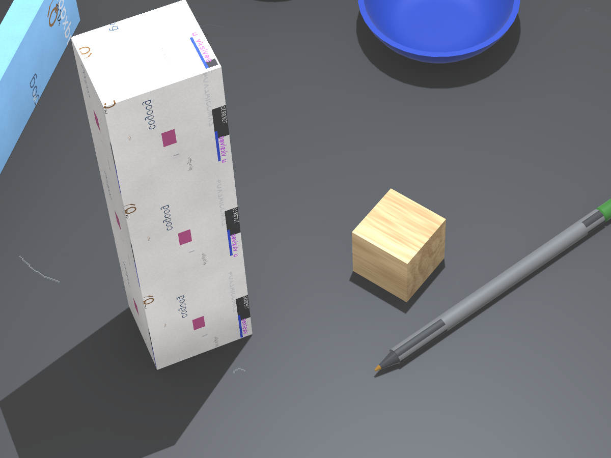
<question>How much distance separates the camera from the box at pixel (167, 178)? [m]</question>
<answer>Approximately 0.673 metres</answer>
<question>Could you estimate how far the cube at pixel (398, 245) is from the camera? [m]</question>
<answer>Approximately 0.772 metres</answer>
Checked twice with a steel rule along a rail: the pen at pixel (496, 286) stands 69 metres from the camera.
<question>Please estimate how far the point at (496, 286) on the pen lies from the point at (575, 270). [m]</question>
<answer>Approximately 0.04 metres</answer>
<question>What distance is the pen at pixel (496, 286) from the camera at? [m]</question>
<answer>It looks closer to 0.784 metres, so I'd double-check that 69 metres.</answer>
